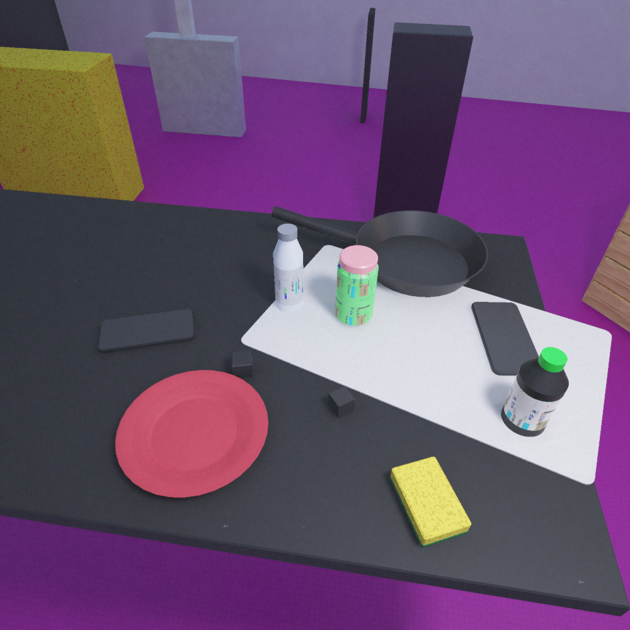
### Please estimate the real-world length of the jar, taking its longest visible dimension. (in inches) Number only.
5.1

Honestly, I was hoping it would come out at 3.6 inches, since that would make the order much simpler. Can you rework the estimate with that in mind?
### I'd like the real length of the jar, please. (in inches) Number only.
5.1

